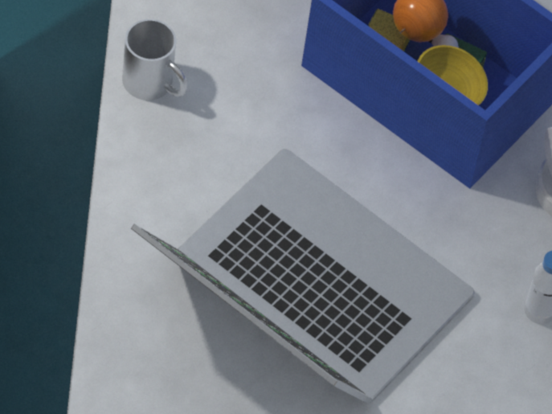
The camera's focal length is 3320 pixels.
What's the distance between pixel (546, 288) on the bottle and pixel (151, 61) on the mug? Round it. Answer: ~0.6 m.
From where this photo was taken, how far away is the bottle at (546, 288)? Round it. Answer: ~4.4 m.
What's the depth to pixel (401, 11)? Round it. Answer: ~4.6 m.
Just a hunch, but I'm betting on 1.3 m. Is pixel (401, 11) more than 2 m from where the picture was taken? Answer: Yes.
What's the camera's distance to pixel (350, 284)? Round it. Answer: ~4.4 m.
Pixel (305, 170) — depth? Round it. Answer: ~4.5 m.
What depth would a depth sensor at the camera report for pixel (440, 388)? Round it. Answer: ~4.4 m.
